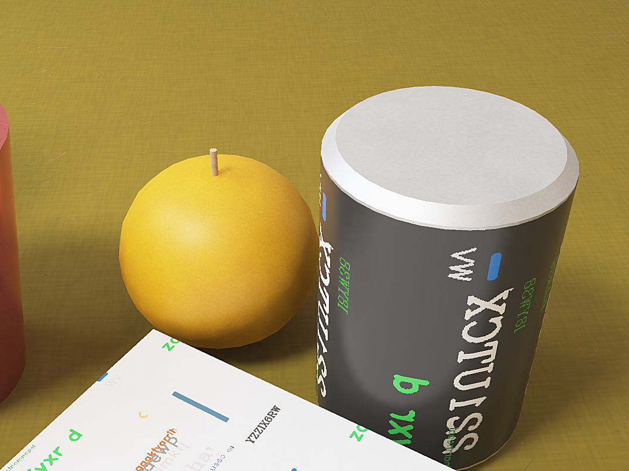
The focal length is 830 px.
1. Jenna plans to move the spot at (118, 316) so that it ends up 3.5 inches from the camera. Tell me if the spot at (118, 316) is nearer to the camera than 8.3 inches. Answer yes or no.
No
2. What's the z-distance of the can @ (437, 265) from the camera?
8.7 inches
